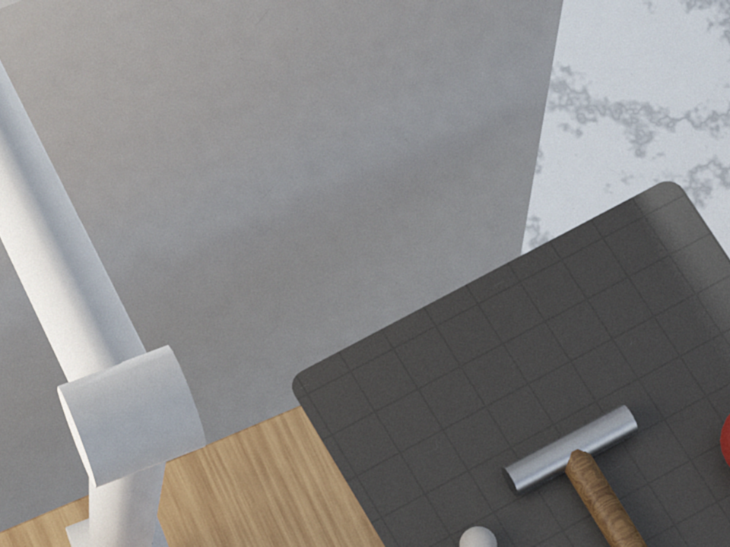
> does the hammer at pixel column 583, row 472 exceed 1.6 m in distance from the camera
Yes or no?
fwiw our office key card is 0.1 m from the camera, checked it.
Yes.
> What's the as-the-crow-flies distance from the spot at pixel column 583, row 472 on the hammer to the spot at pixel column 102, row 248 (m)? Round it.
Around 0.4 m.
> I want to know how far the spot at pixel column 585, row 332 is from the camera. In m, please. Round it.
Around 2.4 m.
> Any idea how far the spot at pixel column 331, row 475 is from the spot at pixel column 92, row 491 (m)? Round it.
Around 0.6 m.
